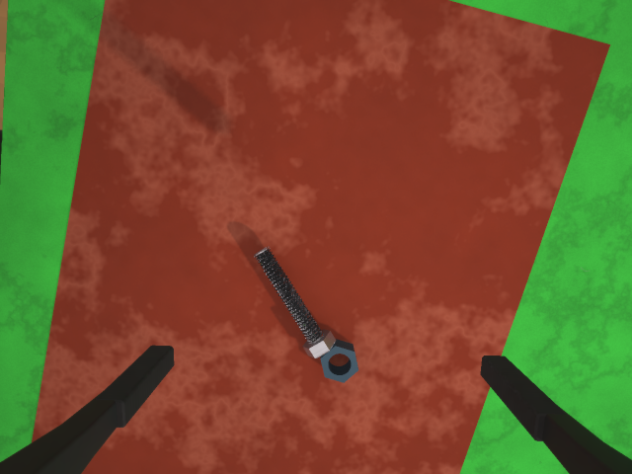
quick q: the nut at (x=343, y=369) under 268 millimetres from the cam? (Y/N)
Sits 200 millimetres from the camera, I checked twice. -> Y
